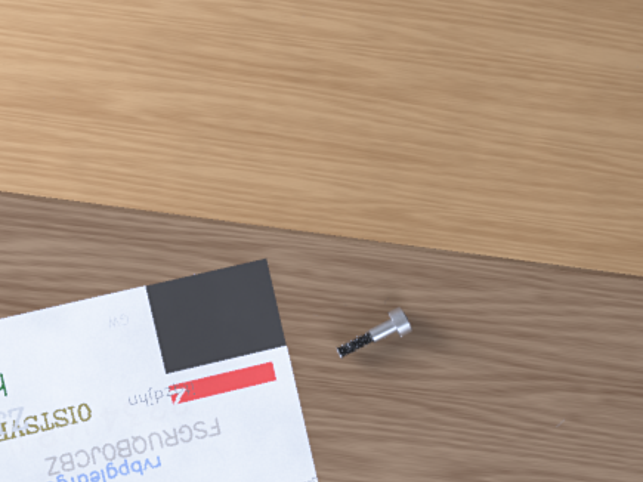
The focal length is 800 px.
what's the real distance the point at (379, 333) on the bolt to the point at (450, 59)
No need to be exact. around 102 centimeters
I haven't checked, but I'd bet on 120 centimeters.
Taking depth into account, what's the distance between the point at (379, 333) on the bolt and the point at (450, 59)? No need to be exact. around 102 centimeters
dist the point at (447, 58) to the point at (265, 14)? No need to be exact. around 30 centimeters
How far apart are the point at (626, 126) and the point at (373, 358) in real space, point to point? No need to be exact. around 109 centimeters
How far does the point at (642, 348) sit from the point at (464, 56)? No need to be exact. around 100 centimeters
